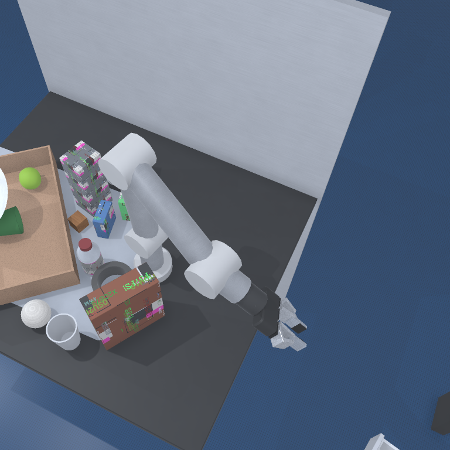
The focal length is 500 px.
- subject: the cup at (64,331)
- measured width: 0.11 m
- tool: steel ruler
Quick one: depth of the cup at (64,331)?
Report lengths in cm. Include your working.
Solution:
Physical size ≈ 11.0 cm (your figure)
Opposite edges: (49, 320), (80, 341)
Size in the image = √((80 - 49)² + (341 - 320)²) = 37 px
Depth = focal length · physical size / size in the image = 500 · 11.0 / 37 = 148.6 cm
